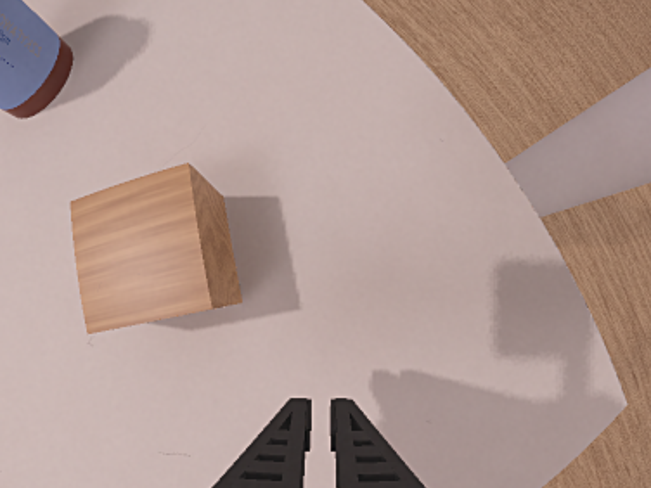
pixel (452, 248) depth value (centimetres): 15.4
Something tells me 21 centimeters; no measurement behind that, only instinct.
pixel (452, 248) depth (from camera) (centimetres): 15.4
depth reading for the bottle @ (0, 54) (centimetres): 11.1
